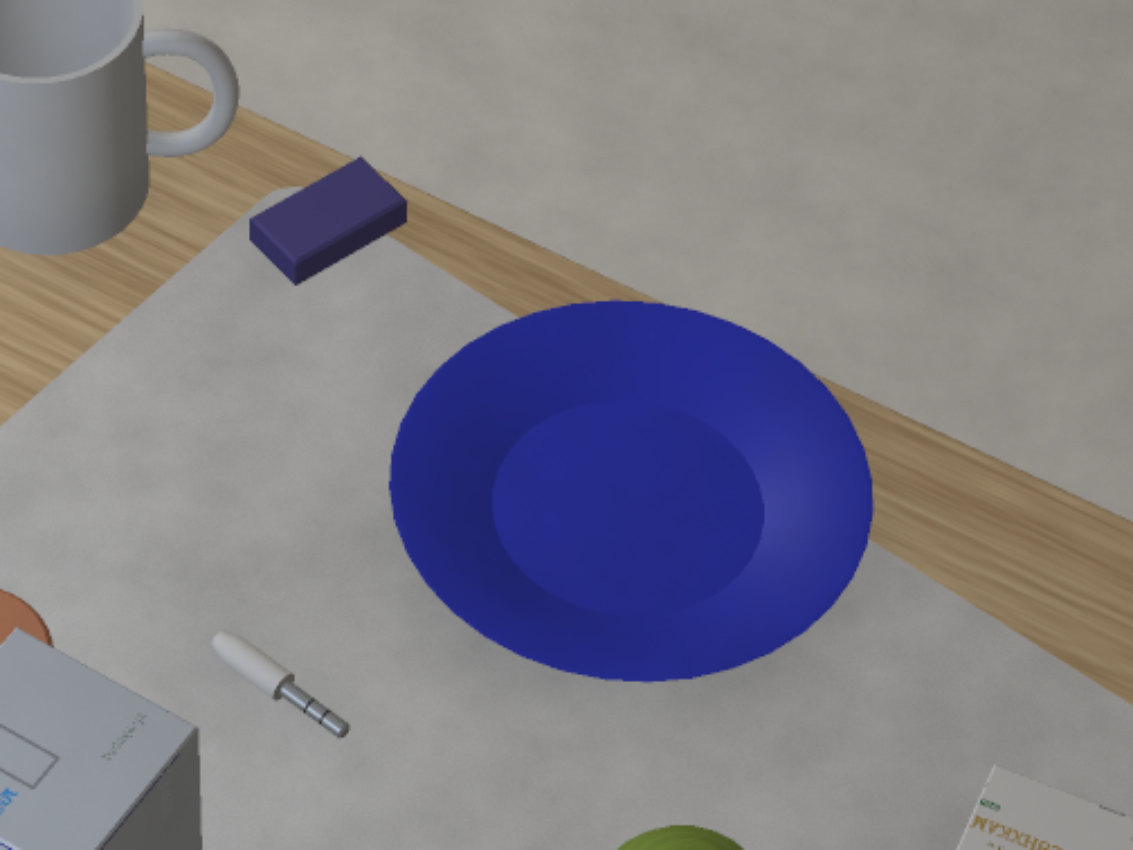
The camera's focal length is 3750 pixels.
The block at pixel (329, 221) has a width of 0.03 m.
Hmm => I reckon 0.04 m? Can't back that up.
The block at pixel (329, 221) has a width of 0.03 m.
